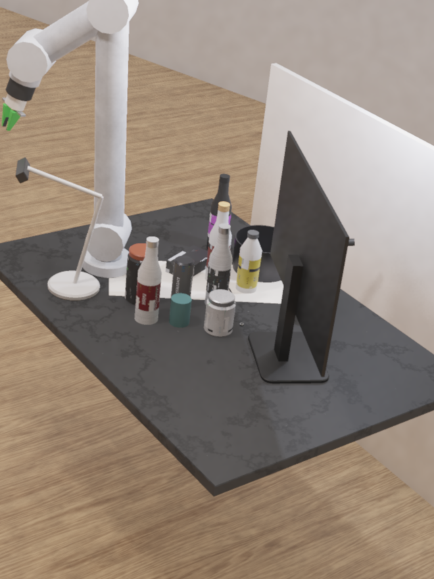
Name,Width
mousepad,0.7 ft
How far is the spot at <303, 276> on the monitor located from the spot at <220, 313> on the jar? 0.9 ft
